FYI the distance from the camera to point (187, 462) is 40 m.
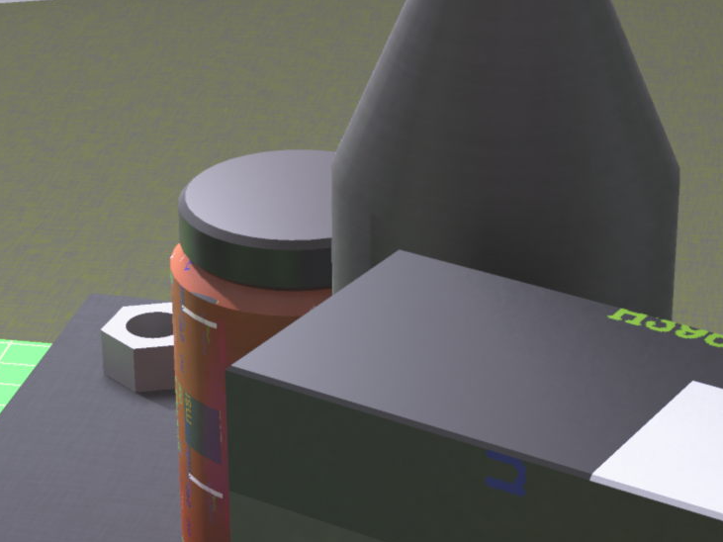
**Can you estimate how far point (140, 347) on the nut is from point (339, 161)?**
about 0.309 m

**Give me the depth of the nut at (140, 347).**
about 0.829 m

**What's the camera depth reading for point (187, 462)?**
40 m can't be right. It looks like about 0.698 m.

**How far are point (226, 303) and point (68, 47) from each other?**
about 3.134 m

